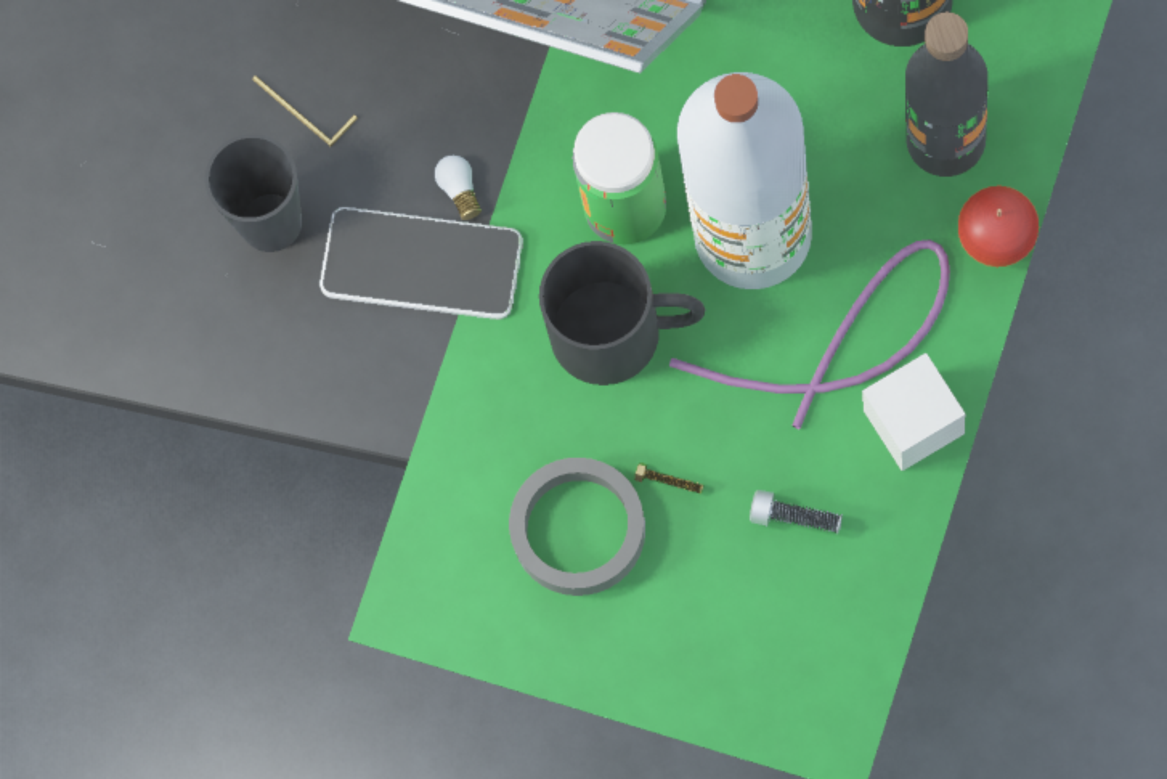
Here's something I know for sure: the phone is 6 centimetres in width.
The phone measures 6 centimetres across.
